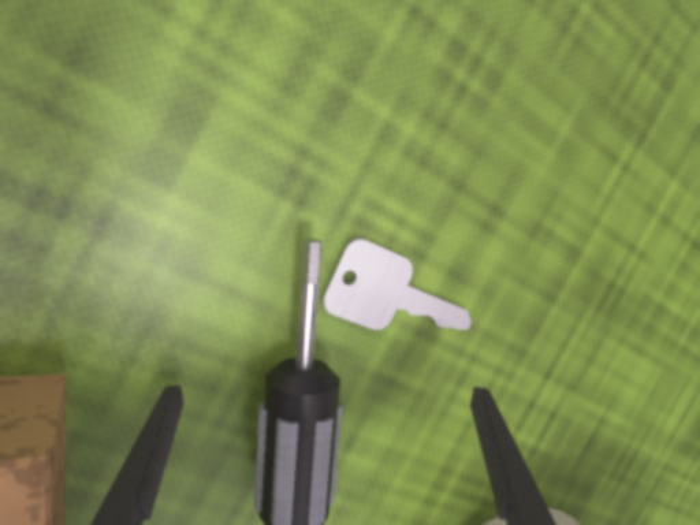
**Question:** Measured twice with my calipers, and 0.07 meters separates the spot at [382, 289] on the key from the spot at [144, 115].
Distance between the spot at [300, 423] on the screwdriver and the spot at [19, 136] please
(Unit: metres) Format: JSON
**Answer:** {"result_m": 0.084}

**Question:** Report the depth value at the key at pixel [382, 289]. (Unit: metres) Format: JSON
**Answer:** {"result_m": 0.151}

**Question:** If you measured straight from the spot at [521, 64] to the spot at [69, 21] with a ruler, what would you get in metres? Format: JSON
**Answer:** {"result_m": 0.108}

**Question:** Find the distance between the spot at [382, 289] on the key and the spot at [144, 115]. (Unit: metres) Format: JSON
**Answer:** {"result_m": 0.07}

